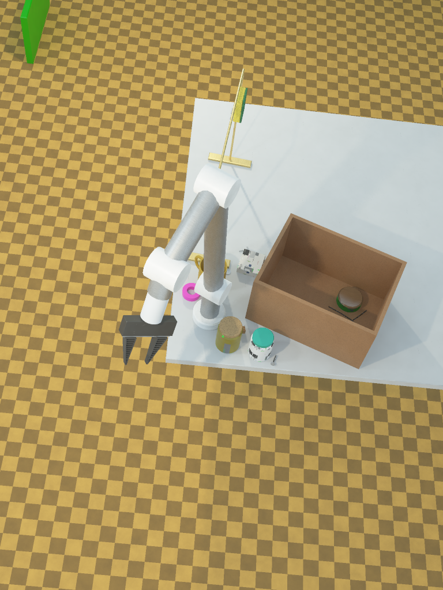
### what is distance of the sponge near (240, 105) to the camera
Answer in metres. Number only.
2.5

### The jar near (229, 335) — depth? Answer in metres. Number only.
2.39

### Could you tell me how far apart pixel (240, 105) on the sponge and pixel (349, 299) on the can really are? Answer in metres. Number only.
0.72

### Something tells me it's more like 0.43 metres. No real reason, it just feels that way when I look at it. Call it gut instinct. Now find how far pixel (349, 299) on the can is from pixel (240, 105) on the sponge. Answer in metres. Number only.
0.72

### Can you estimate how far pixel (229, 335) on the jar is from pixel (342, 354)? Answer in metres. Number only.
0.37

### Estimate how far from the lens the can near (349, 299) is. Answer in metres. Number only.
2.6

